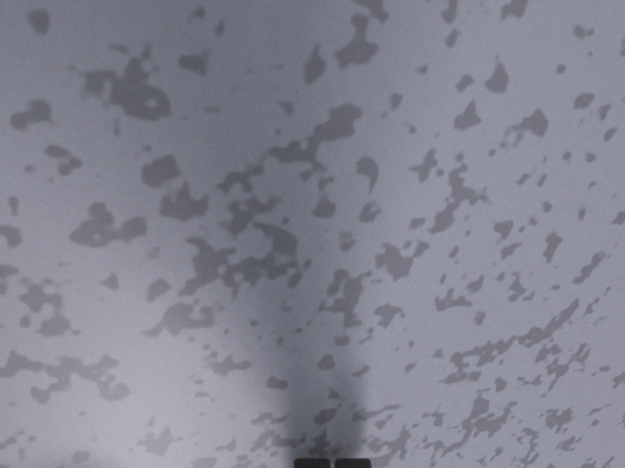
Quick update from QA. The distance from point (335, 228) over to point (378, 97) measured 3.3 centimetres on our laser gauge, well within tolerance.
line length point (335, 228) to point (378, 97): 3.3 centimetres
